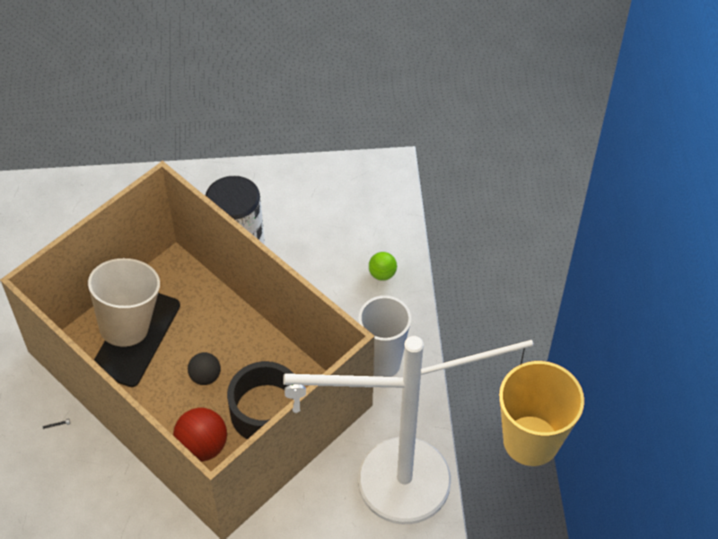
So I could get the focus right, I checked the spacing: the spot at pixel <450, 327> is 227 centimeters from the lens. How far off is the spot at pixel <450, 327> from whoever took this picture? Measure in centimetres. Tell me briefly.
That's given as 227 centimeters.
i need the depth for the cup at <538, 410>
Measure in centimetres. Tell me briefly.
Depth: 127 centimeters.
